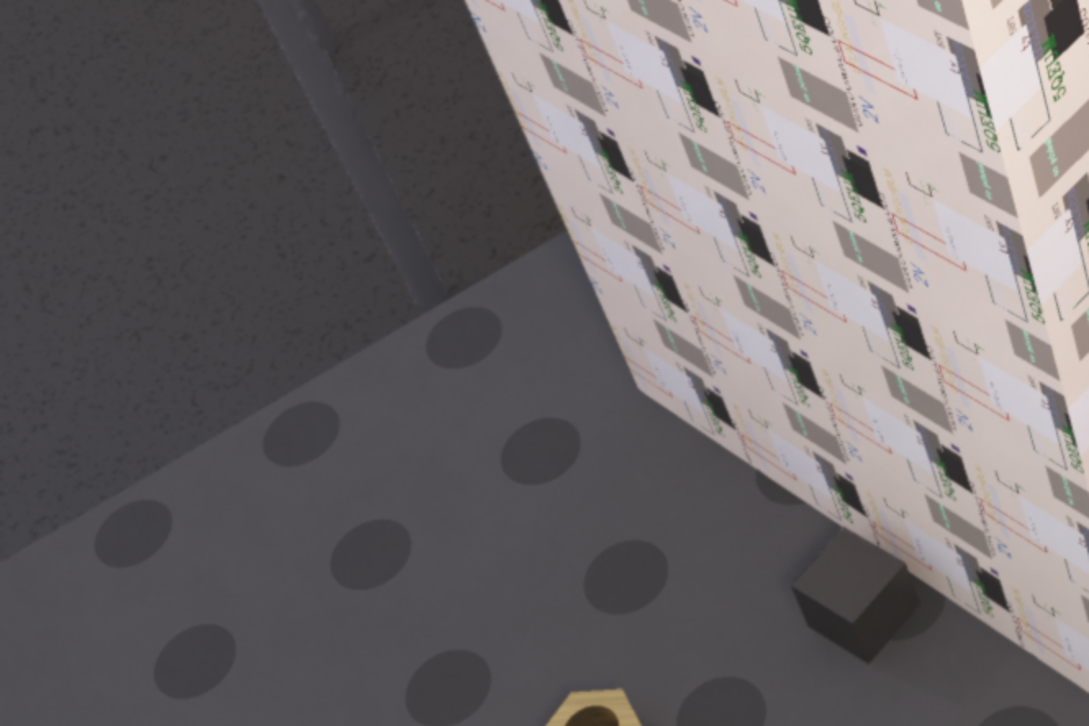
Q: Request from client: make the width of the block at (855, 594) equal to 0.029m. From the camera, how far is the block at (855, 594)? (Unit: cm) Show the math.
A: Physical size ≈ 3.1 cm
Edge pixels: (815, 558), (898, 630)
Size in pixels = √((898 - 815)² + (630 - 558)²) = 110 px
Focal length ≈ 2540 px
Distance = focal length × physical size / size in pixels = 2540 × 3.1 / 110 = 71.6 cm
